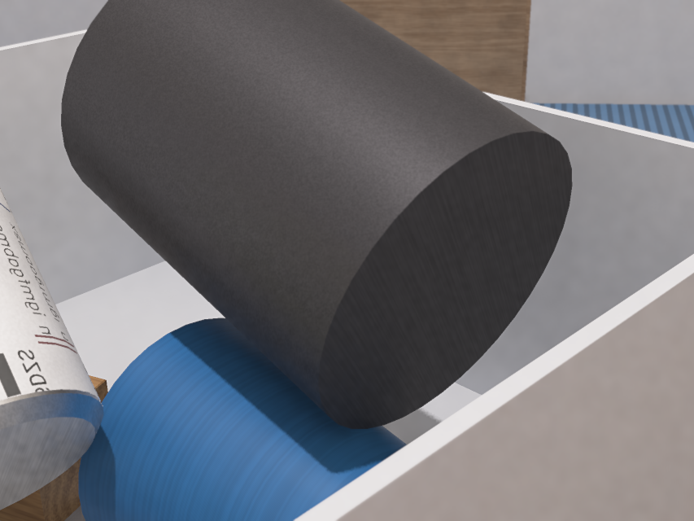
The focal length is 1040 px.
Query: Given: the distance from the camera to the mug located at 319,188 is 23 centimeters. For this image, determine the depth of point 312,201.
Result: 23 centimeters.
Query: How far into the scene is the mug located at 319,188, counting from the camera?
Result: 23 centimeters.
